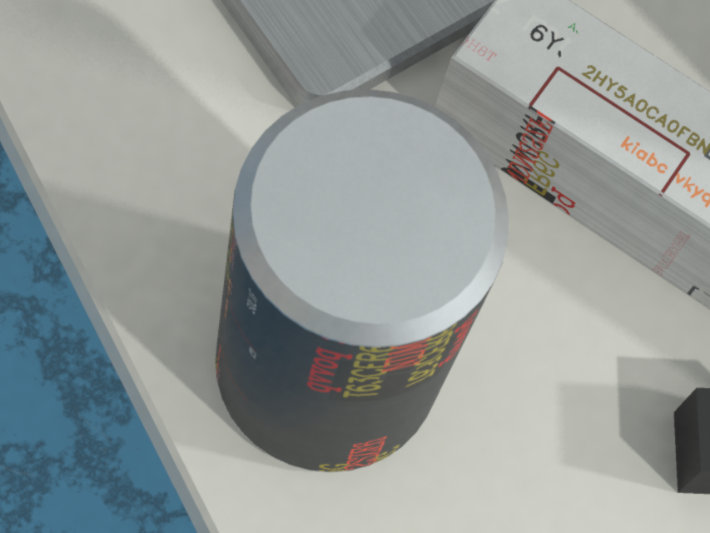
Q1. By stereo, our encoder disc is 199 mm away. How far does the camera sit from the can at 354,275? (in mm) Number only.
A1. 433

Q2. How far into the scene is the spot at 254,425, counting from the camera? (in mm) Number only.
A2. 522

